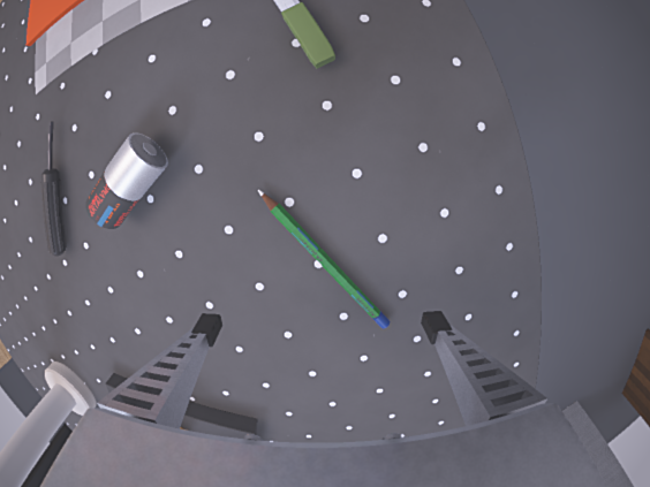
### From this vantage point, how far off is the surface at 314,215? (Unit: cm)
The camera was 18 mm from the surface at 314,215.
18 mm can't be right. It looks like about 18 cm.

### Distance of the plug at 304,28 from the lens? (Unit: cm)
13.1 cm

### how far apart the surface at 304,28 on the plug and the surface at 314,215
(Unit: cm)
11.6 cm

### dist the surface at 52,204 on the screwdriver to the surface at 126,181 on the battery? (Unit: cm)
11 cm

